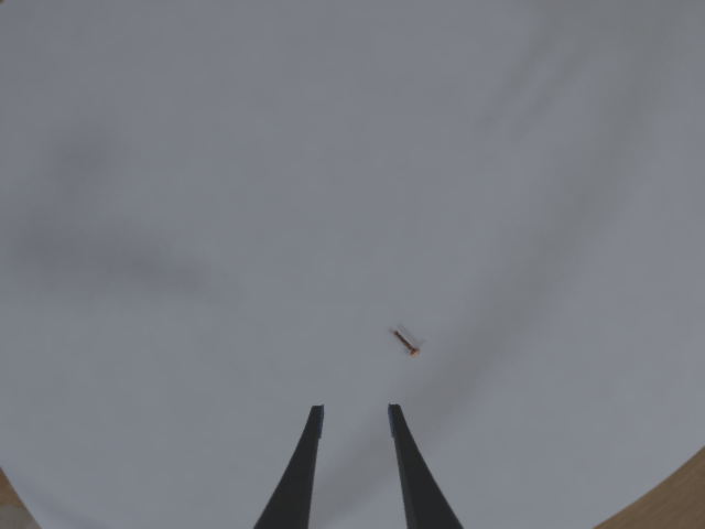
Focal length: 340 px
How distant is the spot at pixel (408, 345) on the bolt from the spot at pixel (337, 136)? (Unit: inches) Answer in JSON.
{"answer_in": 6}
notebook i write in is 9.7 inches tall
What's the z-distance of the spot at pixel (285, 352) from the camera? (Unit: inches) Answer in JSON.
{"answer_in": 9.2}
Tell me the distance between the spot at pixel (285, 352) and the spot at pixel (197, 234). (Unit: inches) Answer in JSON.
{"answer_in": 4.2}
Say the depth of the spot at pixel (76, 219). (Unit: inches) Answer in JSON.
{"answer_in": 9.1}
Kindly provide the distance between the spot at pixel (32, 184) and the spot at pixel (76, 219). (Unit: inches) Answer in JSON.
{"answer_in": 3.6}
